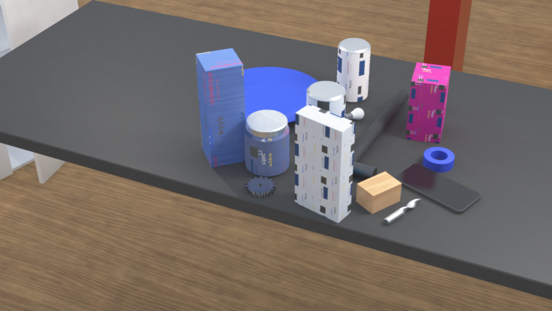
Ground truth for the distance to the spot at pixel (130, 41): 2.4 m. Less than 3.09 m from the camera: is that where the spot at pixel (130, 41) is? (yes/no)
yes
